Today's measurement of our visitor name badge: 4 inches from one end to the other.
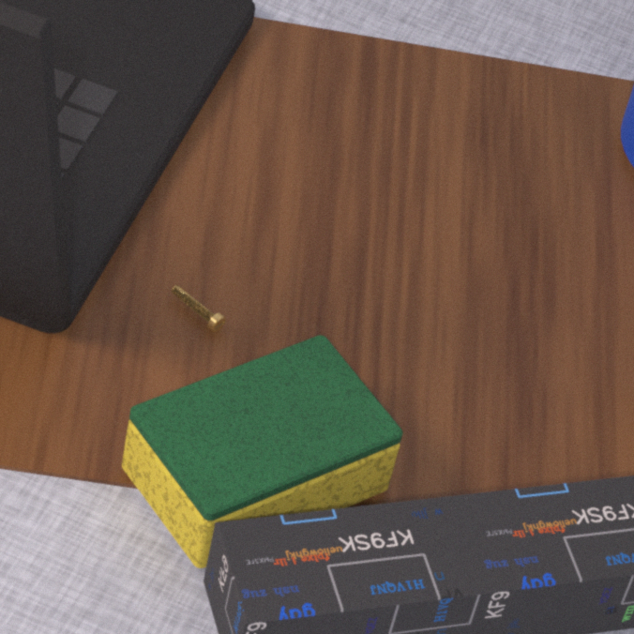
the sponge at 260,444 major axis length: 3.7 inches
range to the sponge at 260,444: 36.9 inches
